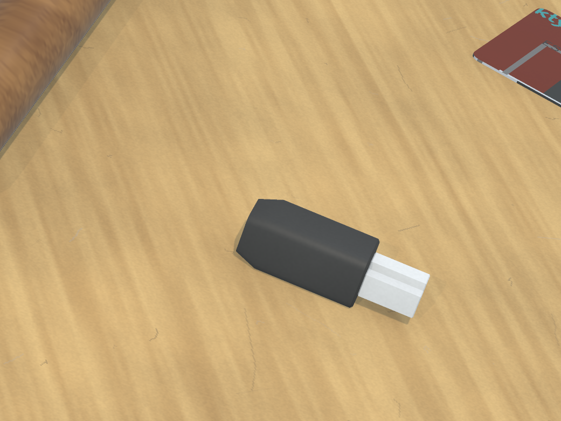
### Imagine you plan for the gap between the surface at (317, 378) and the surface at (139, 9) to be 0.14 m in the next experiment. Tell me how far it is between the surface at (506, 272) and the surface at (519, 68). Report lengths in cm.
roughly 11.8 centimeters

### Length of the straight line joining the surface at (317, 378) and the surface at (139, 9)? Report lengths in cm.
About 16.8 centimeters apart.

